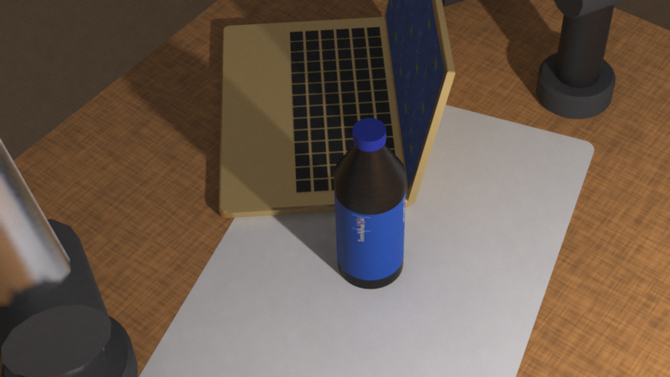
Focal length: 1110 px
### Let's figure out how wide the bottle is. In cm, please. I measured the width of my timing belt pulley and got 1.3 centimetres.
about 6.6 centimetres

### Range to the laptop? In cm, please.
about 128.6 centimetres

